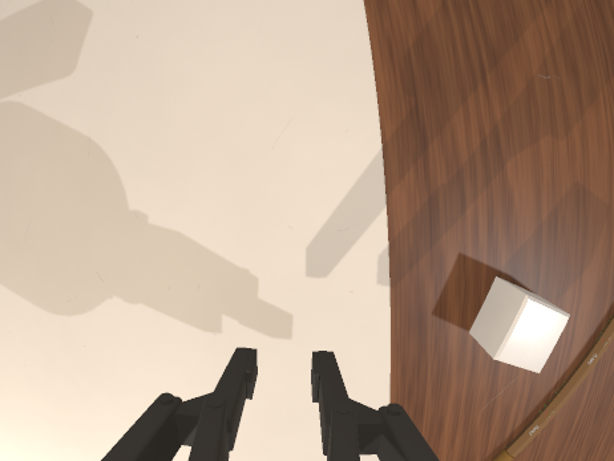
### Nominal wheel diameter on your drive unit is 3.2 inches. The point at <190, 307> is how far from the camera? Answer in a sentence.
The point at <190, 307> sits 6.1 inches from the camera.

